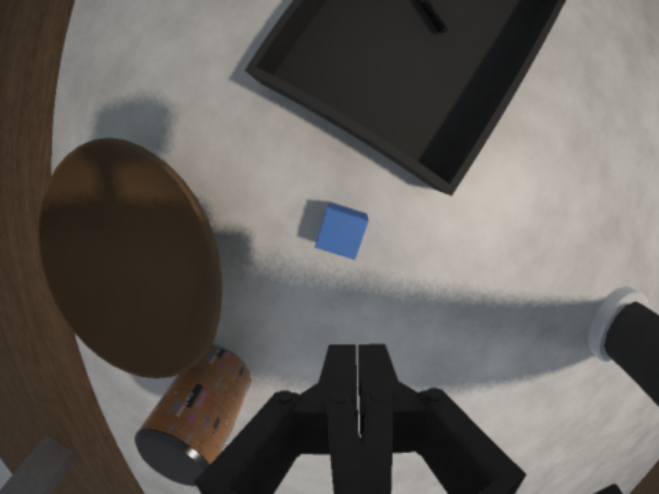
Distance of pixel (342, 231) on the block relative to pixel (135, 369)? Around 8.4 inches.
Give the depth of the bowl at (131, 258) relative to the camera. 10.3 inches, roughly.
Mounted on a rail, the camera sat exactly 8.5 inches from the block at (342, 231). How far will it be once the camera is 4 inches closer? It works out to 4.5 inches.
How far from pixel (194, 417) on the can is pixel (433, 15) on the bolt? Straight line: 13.5 inches.
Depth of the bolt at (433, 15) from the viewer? Depth: 7.2 inches.
